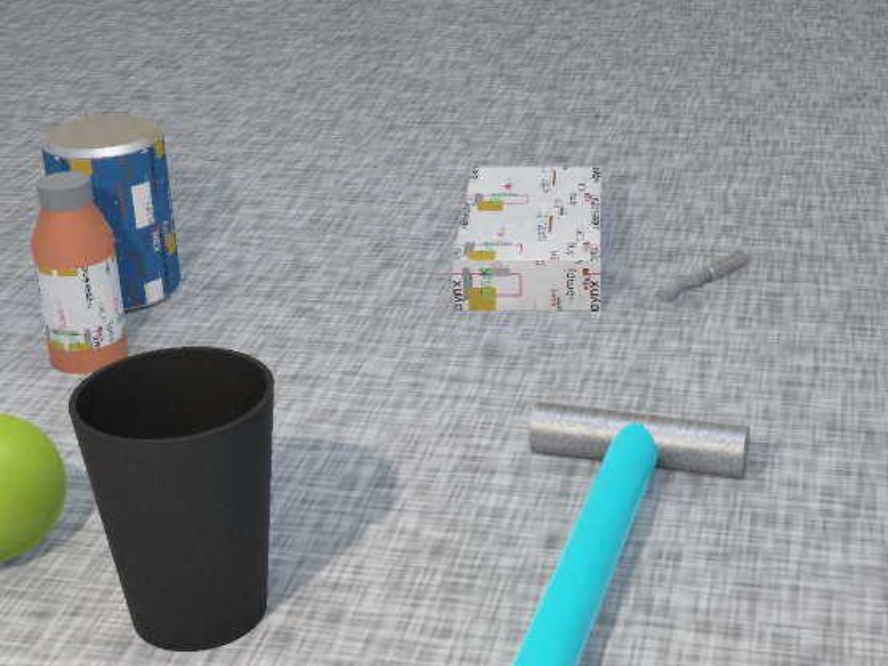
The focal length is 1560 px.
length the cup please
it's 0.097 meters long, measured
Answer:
0.097 meters
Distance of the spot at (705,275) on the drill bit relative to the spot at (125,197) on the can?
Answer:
about 0.272 meters
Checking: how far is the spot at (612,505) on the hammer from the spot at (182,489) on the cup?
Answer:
about 0.152 meters
